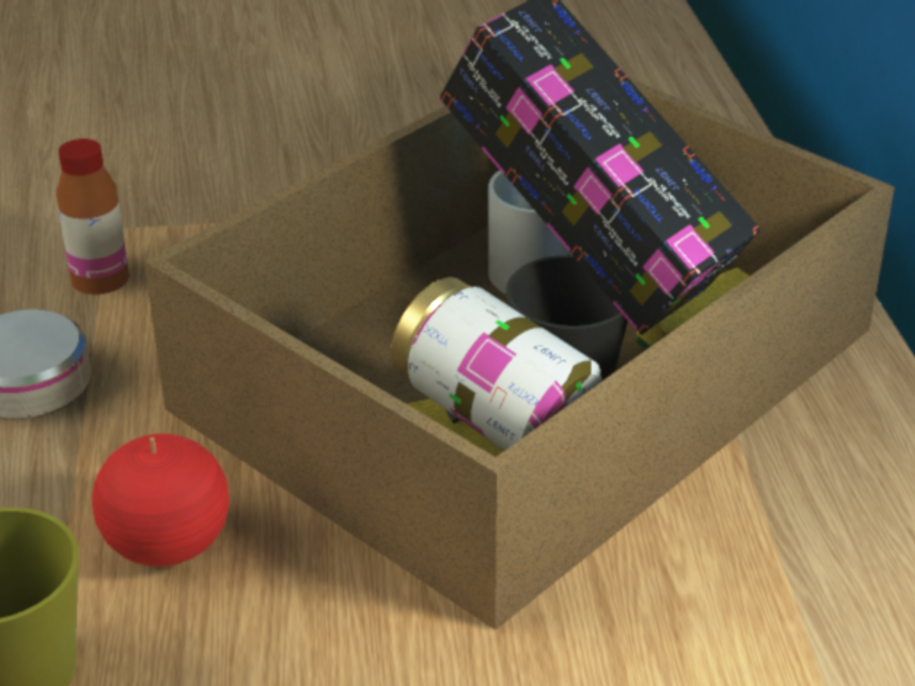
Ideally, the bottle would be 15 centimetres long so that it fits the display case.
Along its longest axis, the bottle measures 11.7 centimetres.
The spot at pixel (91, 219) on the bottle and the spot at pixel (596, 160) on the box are 39 centimetres apart.
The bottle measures 4.2 centimetres across.
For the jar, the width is 7.2 centimetres.
